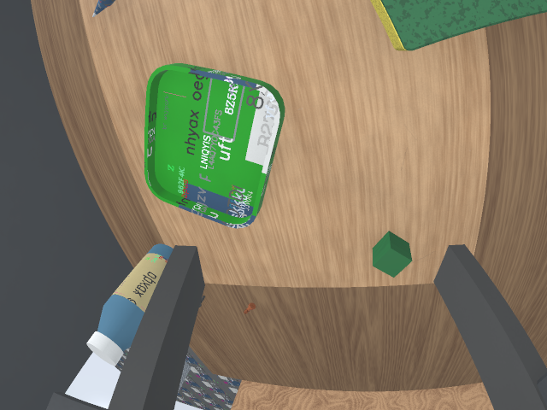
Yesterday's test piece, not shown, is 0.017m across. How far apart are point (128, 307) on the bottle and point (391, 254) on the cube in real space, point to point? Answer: 0.21m
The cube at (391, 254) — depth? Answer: 0.18m
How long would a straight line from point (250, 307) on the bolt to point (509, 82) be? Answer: 0.29m
